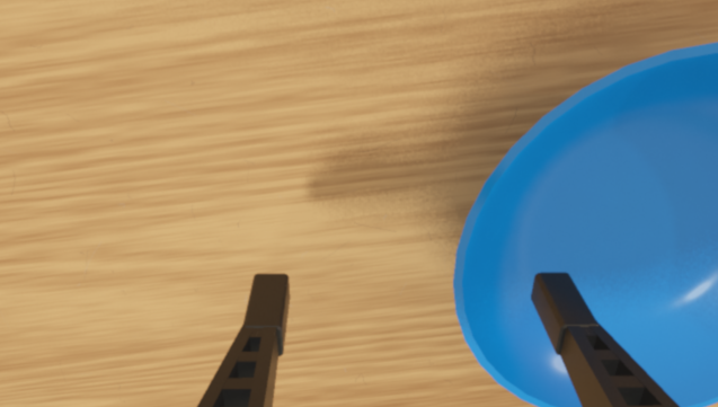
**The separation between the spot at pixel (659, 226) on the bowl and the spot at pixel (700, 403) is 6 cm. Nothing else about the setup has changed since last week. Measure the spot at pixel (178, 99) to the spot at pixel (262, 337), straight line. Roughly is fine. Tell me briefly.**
8 cm

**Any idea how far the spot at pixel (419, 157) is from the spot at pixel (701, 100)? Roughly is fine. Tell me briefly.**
Straight line: 8 cm.

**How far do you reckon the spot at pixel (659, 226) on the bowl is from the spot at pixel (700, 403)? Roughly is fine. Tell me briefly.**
Straight line: 6 cm.

